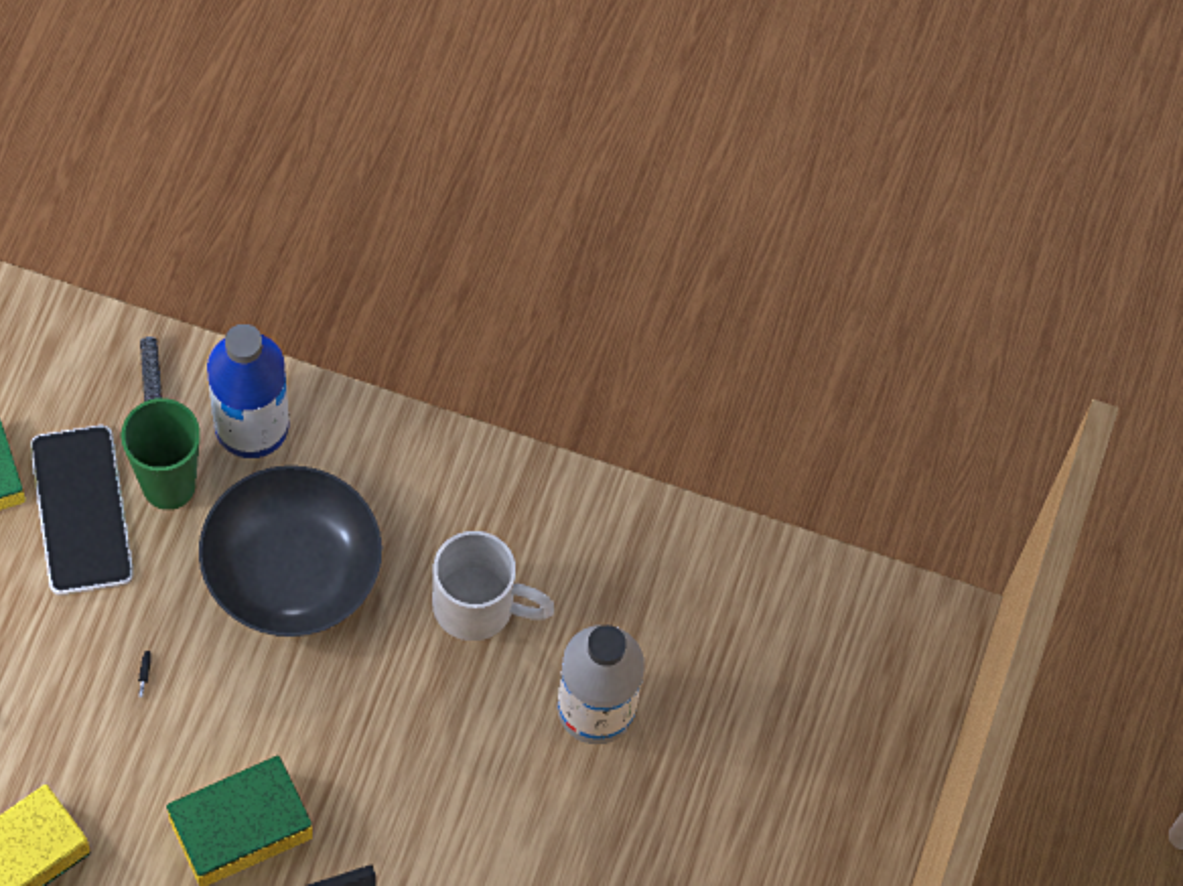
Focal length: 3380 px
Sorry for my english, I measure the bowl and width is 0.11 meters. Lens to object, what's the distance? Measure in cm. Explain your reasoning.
Actual span: about 11.0 cm (as stated)
Edges: (199, 551), (380, 551)
Span in pixels = 380 - 199 = 181 px
Distance from the camera = focal length * actual span / span in pixels = 3380 * 11.0 / 181 = 205.4 cm
